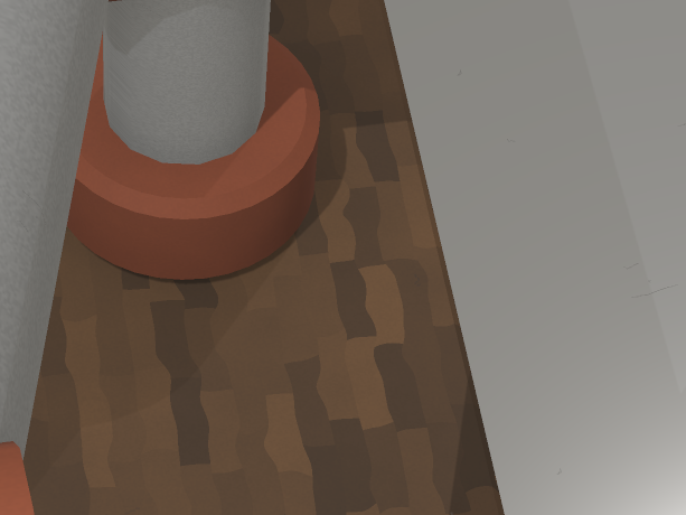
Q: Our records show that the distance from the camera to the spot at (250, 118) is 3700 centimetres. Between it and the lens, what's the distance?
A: 3700 centimetres can't be right. It looks like about 80.5 centimetres.
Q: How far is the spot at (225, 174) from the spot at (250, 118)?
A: ~1.7 centimetres.
